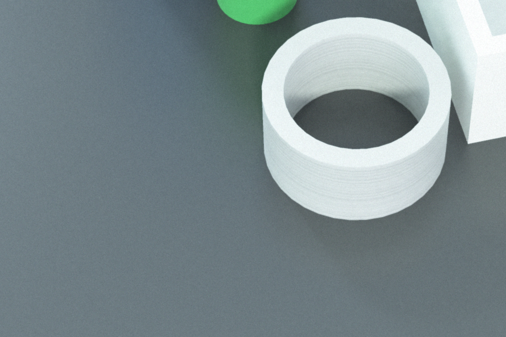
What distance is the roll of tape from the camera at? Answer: 1003 millimetres
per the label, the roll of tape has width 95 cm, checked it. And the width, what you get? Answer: That 95 cm doesn't fit this picture. I'd estimate 95 millimetres.
